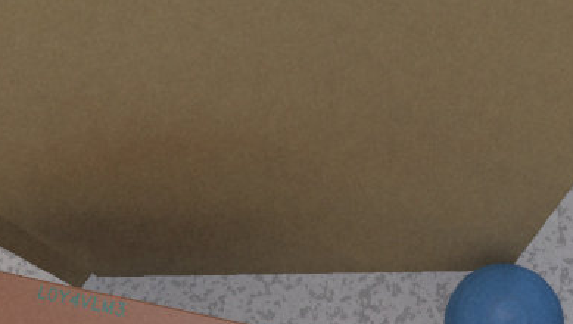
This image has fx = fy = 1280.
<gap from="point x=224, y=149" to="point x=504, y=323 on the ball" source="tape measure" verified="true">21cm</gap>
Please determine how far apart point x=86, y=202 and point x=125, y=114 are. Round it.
~11cm.
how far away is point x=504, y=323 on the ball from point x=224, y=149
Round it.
21cm.
